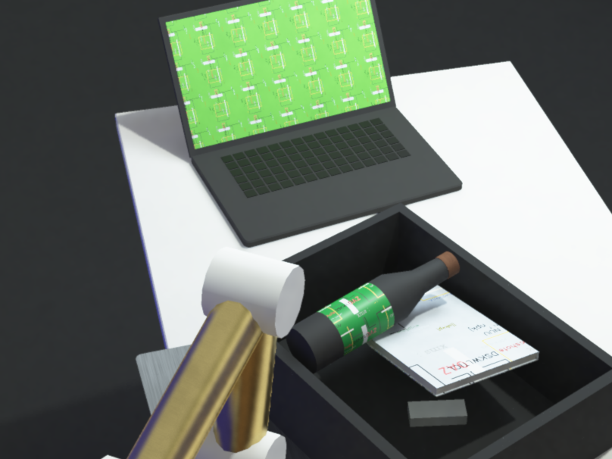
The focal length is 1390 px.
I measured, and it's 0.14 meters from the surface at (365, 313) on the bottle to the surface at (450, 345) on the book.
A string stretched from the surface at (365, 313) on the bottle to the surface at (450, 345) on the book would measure 0.14 meters.
